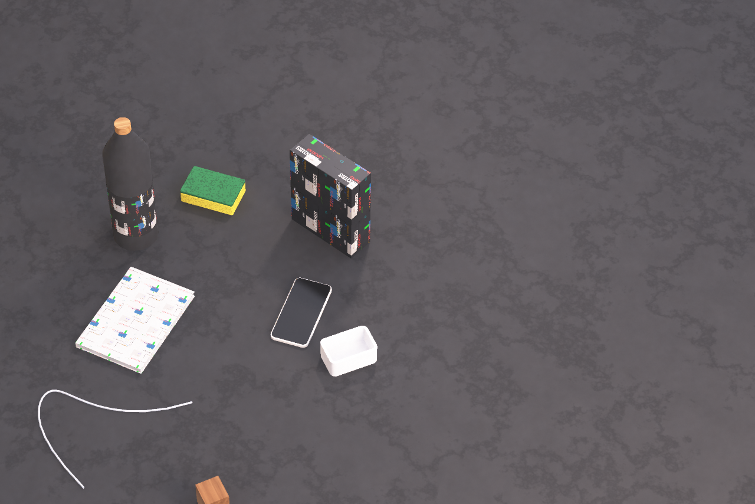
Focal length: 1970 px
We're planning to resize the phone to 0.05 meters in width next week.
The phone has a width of 0.07 meters.
